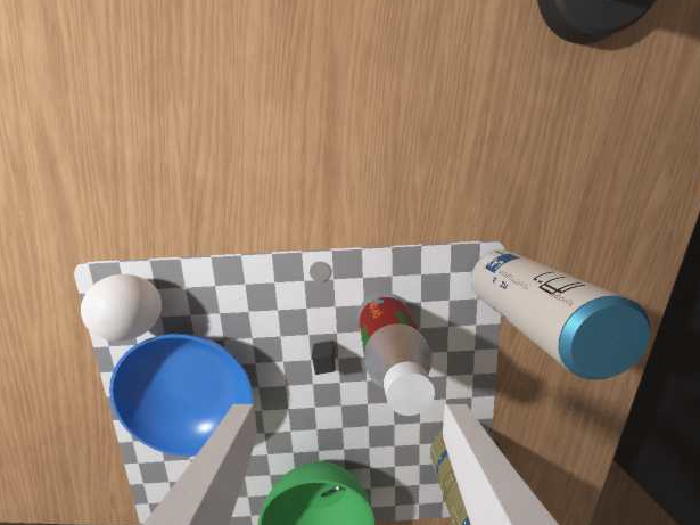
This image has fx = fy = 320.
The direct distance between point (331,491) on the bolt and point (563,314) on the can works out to 314 mm.
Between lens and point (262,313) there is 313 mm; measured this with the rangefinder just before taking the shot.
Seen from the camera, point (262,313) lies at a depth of 313 mm.
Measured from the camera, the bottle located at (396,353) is 217 mm away.
